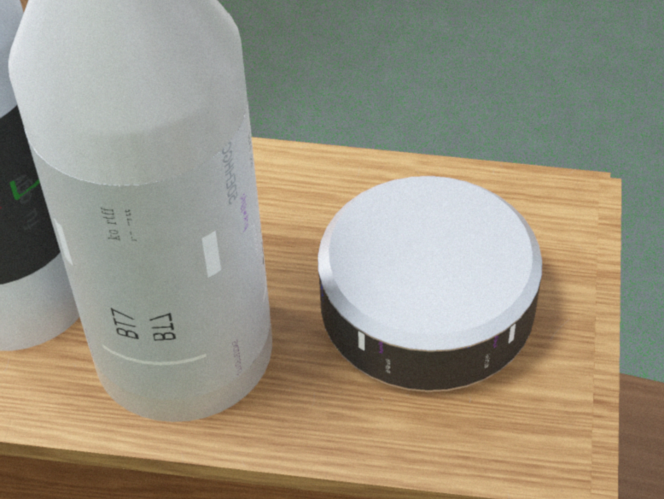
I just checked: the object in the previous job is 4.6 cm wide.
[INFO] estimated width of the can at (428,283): 8 cm
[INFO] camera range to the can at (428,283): 47 cm
